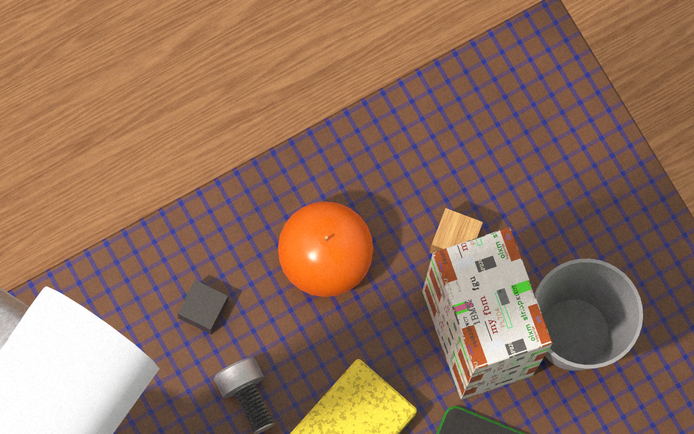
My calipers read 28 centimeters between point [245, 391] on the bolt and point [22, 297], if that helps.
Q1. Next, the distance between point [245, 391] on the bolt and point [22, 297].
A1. 28 centimeters

